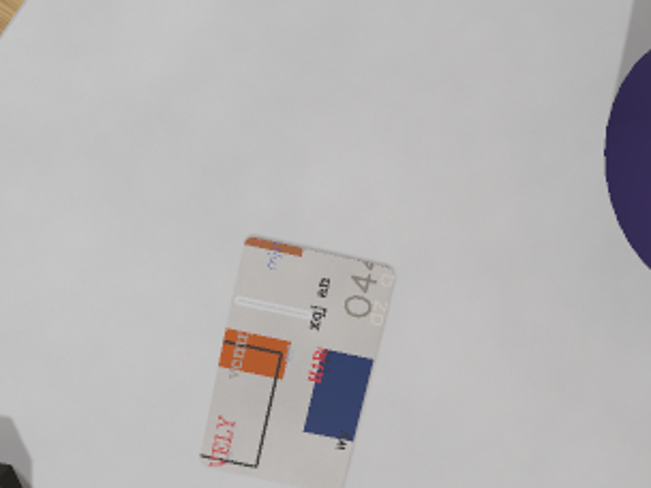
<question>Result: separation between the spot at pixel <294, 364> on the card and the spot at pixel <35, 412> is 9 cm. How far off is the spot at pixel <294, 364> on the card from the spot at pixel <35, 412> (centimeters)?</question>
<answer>9 cm</answer>
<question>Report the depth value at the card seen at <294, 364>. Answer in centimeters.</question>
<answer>24 cm</answer>
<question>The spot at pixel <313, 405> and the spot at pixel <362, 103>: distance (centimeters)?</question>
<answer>10 cm</answer>
